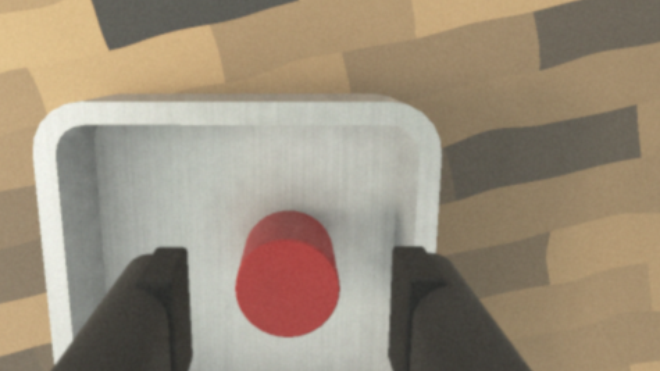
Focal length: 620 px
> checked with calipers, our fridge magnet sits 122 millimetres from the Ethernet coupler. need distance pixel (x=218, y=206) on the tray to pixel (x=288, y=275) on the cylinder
48 millimetres
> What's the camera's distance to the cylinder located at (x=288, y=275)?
191 millimetres
